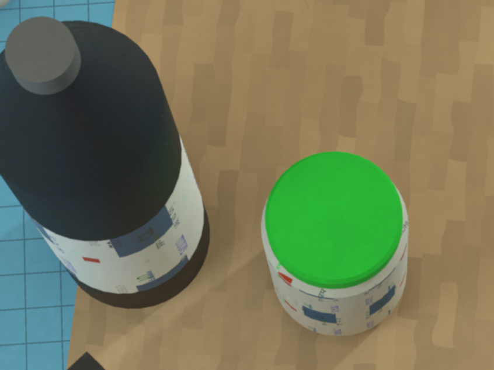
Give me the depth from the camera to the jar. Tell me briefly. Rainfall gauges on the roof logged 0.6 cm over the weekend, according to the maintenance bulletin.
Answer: Depth: 96.4 cm.
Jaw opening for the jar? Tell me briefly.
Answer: About 7.6 cm across.
